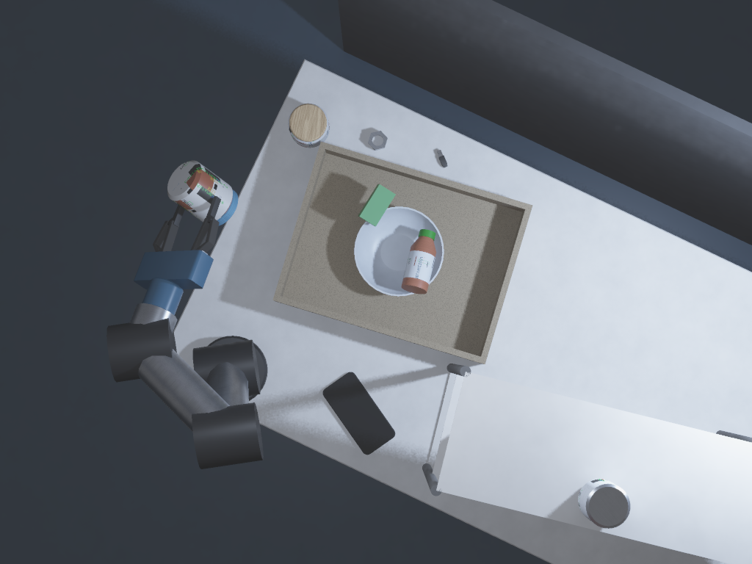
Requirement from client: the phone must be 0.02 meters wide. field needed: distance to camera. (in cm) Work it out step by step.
Physical size ≈ 7.0 cm
Edge pixels: (343, 424), (374, 402)
Apparent size = √((374 − 343)² + (424 − 402)²) = 38 px
Focal length ≈ 1950 px
Distance = focal length × physical size / apparent size = 1950 × 7.0 / 38 = 359.2 cm
